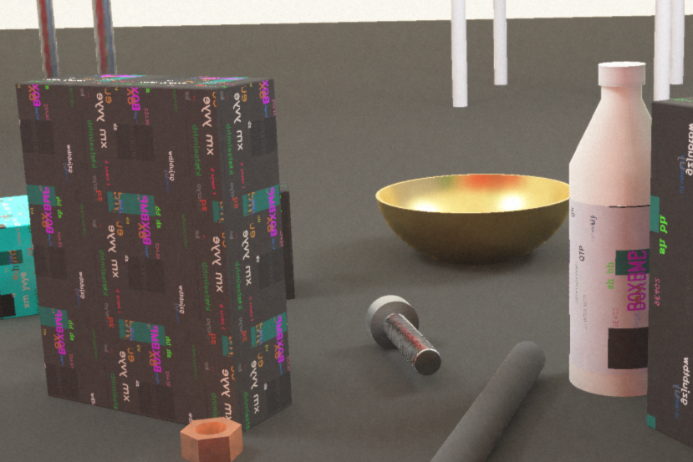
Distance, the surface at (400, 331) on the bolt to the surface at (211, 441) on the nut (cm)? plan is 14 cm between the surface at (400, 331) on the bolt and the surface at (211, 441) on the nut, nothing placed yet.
20.1 cm
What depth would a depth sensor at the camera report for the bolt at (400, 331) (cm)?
86.9 cm
